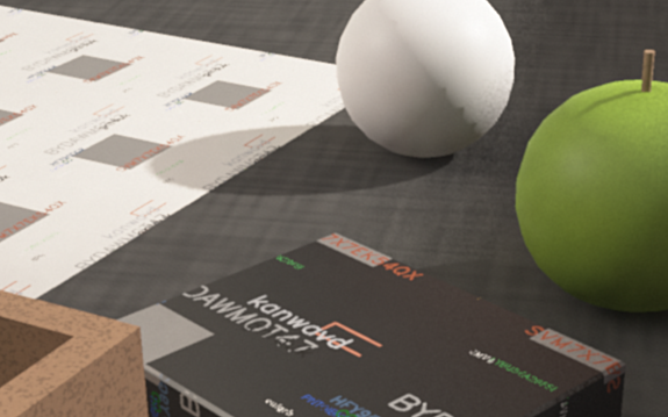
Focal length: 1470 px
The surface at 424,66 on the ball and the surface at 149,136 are 106 mm apart.
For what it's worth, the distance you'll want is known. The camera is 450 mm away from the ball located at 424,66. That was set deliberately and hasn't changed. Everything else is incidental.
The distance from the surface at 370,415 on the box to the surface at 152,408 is 50 mm.
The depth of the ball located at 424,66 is 450 mm.
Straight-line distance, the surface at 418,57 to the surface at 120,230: 104 mm.
